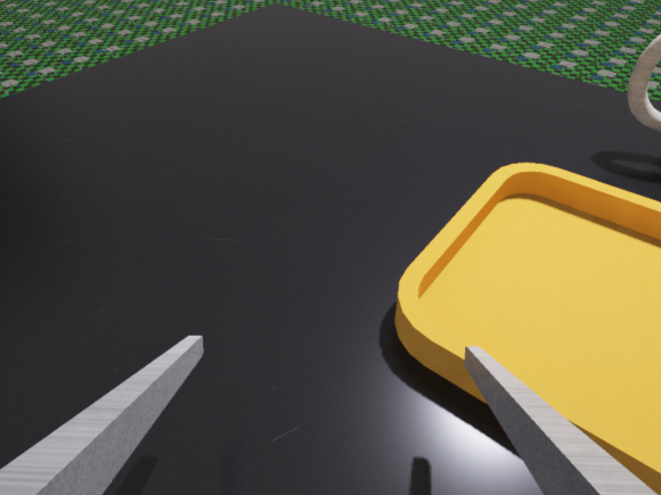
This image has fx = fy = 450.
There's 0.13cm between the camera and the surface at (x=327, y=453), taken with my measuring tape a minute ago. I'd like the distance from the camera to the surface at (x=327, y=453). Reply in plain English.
About 15.7cm, going by the photo. Is 0.13cm a typo?
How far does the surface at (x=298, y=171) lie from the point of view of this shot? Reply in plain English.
It's roughly 28cm from the lens.
